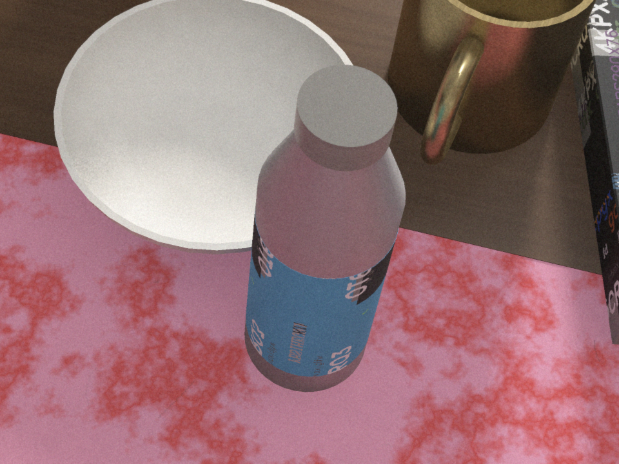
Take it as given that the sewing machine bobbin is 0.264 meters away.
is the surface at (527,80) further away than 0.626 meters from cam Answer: nope
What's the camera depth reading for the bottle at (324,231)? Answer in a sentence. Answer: The depth of the bottle at (324,231) is 0.408 meters.
